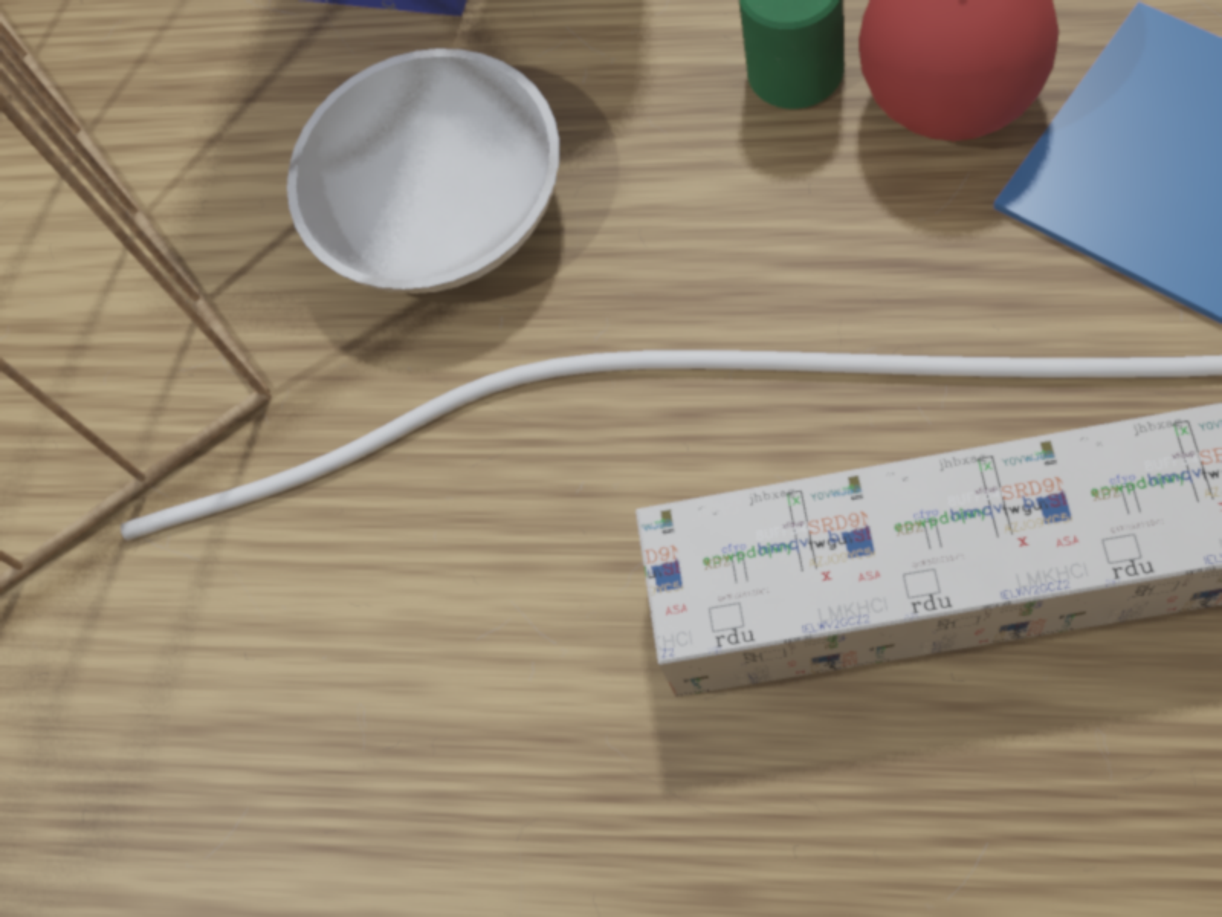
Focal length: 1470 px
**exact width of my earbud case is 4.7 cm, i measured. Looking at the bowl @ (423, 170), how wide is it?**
Looks like 9.1 cm.

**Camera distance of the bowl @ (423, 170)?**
The depth is 50.9 cm.

